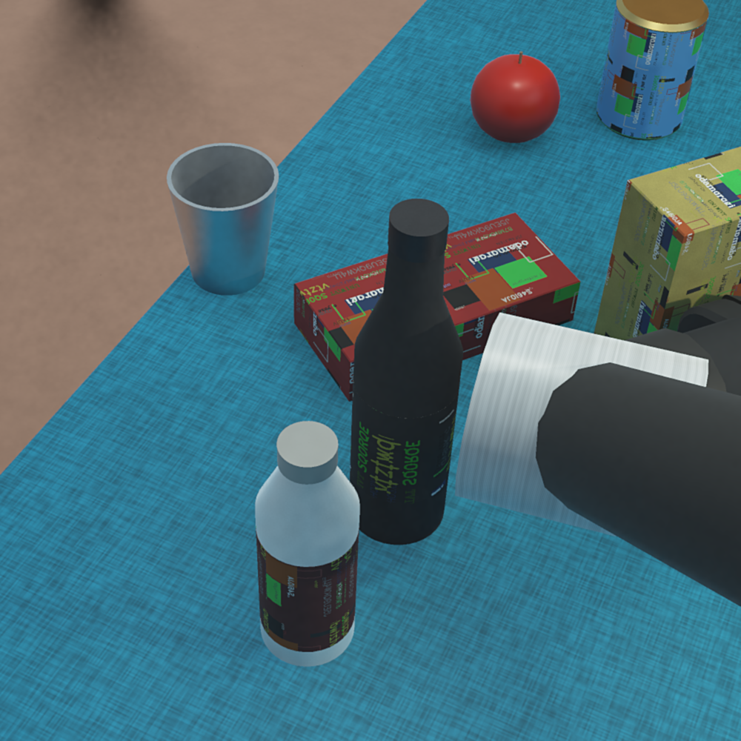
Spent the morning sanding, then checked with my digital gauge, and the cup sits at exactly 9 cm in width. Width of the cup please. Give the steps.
True size = 9.0 cm, as given
So the width is 9.0 cm.
